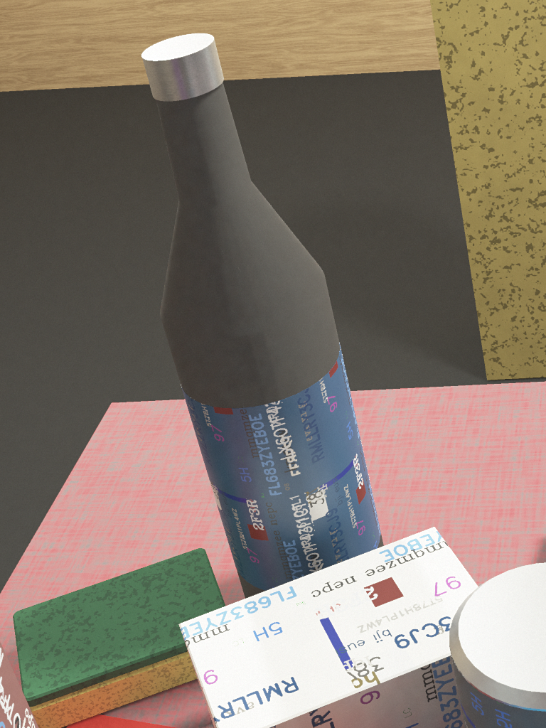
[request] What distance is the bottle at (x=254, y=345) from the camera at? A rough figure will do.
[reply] 0.53 m
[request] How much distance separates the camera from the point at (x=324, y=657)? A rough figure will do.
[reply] 0.53 m
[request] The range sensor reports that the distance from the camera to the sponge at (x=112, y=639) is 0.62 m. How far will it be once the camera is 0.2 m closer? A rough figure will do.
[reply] 0.42 m
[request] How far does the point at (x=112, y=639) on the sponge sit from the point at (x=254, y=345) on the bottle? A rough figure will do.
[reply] 0.19 m
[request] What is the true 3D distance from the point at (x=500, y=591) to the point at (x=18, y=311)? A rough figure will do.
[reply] 2.58 m
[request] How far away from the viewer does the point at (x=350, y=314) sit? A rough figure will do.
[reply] 2.6 m
